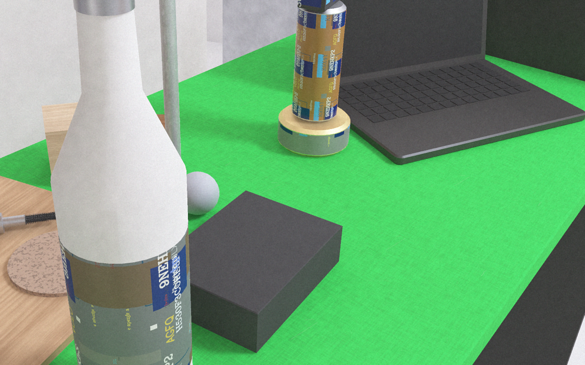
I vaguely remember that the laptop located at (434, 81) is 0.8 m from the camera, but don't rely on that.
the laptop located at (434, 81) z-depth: 0.992 m
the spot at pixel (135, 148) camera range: 0.373 m
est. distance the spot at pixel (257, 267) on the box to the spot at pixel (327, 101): 0.286 m
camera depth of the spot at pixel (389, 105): 0.915 m
